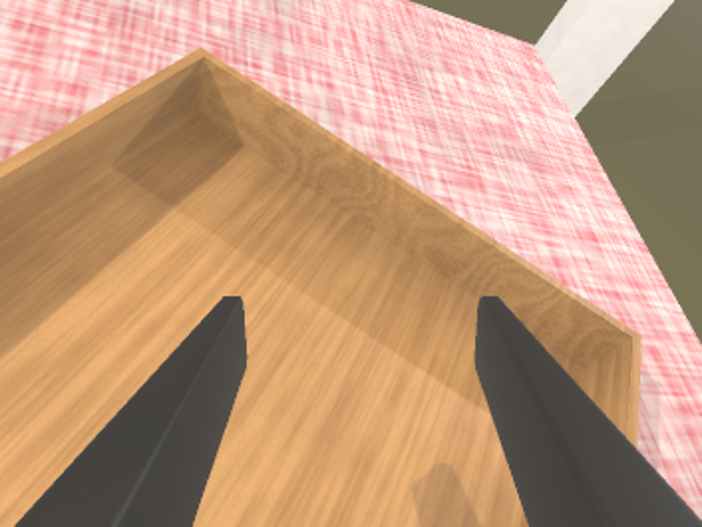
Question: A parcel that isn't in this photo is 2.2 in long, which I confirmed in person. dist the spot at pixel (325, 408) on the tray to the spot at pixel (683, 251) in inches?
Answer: Somewhere around 94.3 in.

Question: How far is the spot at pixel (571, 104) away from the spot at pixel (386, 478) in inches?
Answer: Roughly 84.1 in in a straight line.

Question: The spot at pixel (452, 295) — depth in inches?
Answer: Roughly 10.4 in from the viewpoint.

